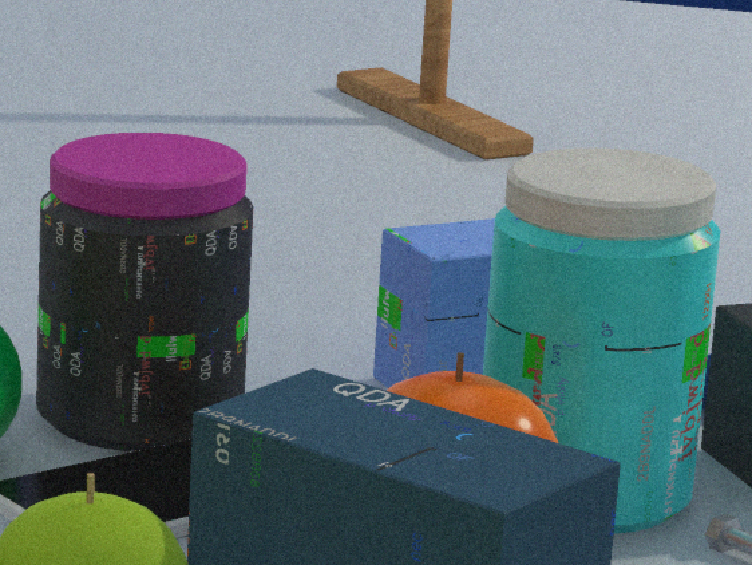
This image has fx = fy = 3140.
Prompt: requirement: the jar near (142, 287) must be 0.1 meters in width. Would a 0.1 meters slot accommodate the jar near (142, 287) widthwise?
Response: yes

